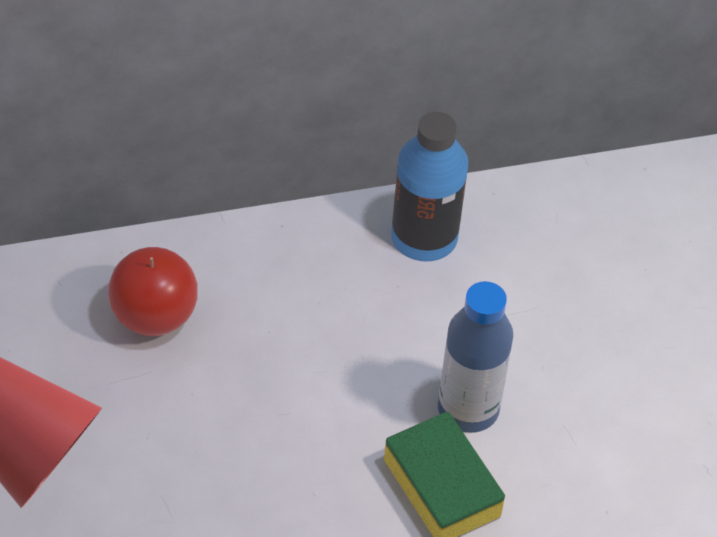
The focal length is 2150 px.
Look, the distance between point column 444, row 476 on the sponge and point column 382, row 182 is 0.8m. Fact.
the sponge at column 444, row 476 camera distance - 1.6m.
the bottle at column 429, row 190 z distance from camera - 1.6m.
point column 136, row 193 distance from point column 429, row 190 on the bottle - 0.7m.
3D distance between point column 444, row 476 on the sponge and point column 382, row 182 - 0.8m.
